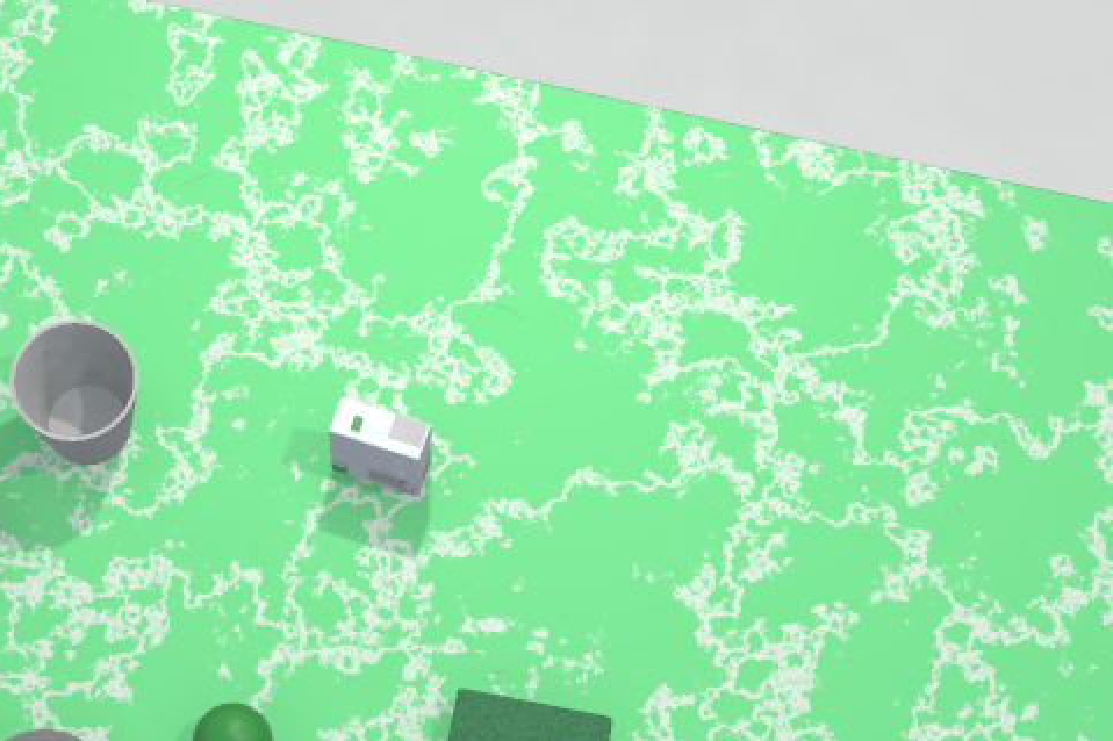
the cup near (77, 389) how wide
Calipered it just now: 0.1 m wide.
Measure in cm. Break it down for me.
True span ≈ 10.0 cm (as stated)
So the width is 10.0 cm.
